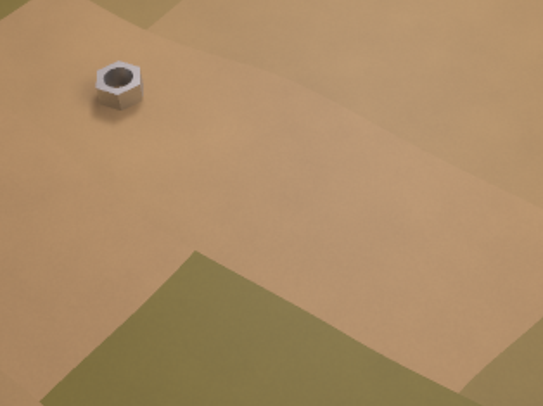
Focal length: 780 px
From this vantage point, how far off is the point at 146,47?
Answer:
Around 24.9cm
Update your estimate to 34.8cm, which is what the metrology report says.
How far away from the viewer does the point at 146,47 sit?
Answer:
34.8cm
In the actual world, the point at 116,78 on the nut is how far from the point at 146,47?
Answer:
Around 2.6cm
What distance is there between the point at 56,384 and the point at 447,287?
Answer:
Around 13.3cm
